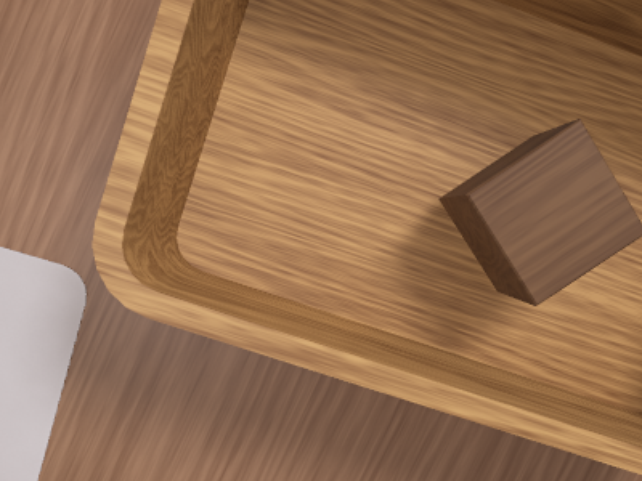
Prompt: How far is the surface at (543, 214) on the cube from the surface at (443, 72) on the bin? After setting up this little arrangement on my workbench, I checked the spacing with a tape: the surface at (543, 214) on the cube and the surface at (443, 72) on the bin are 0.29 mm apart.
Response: I think there's been a mix-up: it looks like 72 mm, not 0.29 mm.

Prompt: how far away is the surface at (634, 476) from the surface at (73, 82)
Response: Approximately 272 mm

